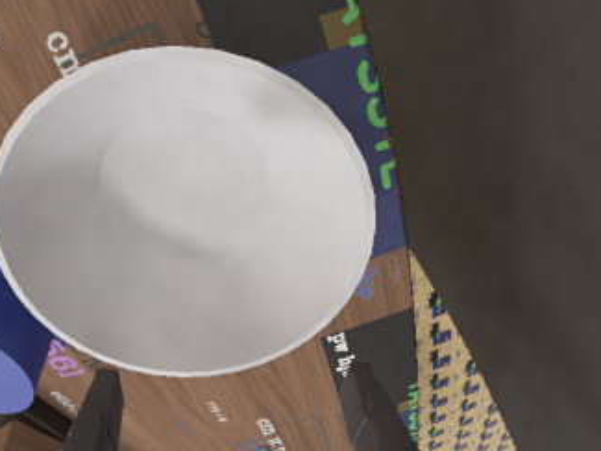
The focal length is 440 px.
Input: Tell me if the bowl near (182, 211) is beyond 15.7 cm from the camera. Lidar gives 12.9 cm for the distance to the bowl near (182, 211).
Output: no
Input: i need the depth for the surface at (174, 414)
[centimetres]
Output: about 19.2 cm
